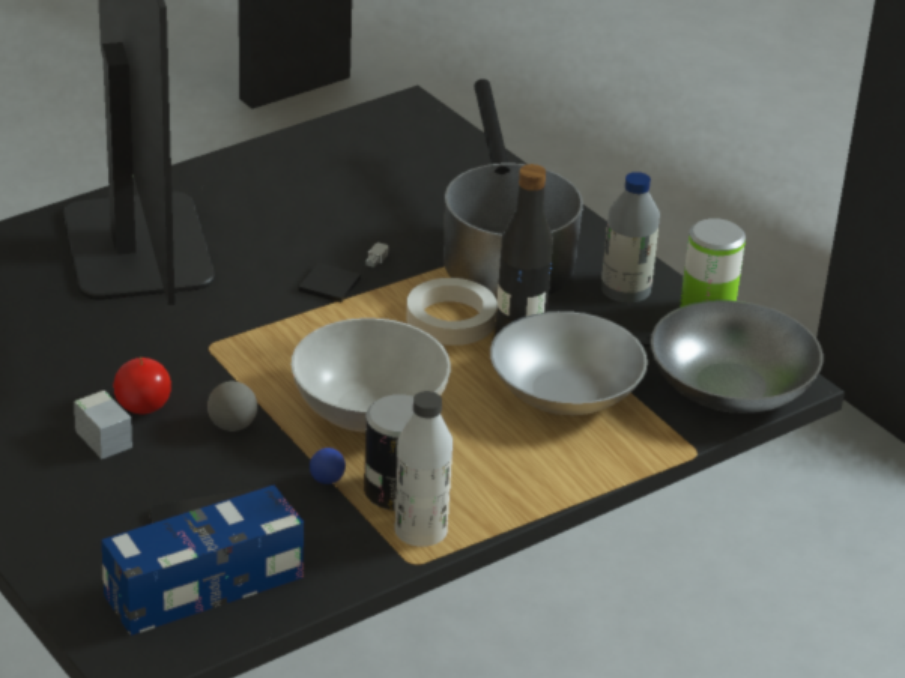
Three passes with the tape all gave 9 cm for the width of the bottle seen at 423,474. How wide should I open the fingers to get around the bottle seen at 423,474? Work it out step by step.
True span = 9.0 cm (from the question)
So the width is 9.0 cm.
